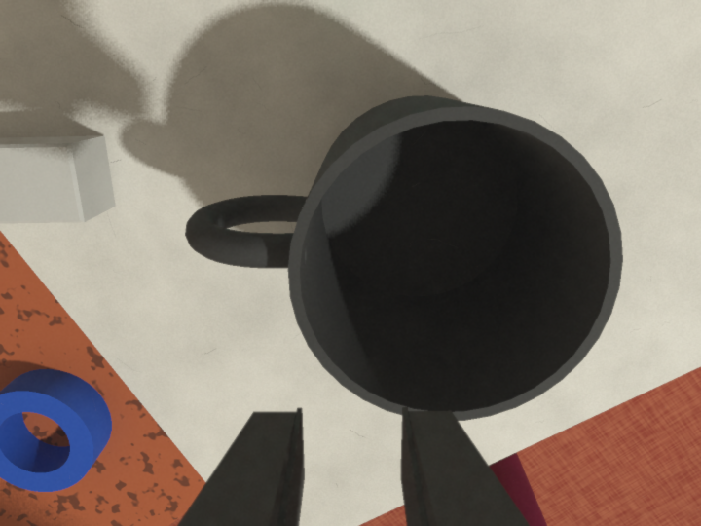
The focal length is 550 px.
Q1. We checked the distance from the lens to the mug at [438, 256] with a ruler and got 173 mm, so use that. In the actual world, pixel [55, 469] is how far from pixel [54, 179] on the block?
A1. 104 mm

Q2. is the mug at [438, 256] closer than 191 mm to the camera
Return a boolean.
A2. true

